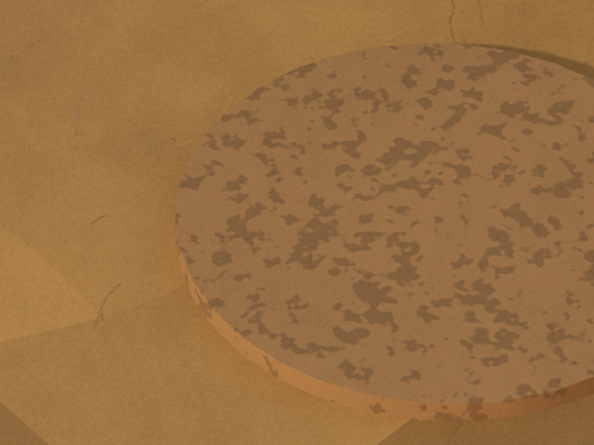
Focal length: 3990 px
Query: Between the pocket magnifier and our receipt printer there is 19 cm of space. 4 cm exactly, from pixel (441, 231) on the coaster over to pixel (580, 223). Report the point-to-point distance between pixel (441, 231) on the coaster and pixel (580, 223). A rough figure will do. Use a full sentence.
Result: The 3D distance between pixel (441, 231) on the coaster and pixel (580, 223) comes to 4 cm.
